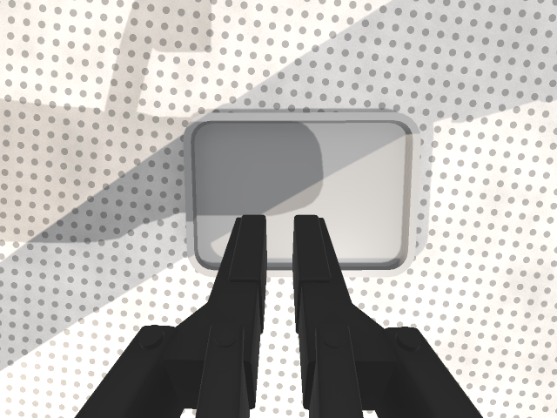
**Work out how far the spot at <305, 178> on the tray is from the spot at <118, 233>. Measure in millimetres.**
Around 136 mm.

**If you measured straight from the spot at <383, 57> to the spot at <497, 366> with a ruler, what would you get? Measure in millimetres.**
Around 236 mm.

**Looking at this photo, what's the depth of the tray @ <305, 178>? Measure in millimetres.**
Around 184 mm.

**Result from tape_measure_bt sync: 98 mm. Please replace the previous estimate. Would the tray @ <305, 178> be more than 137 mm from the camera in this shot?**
Nope.

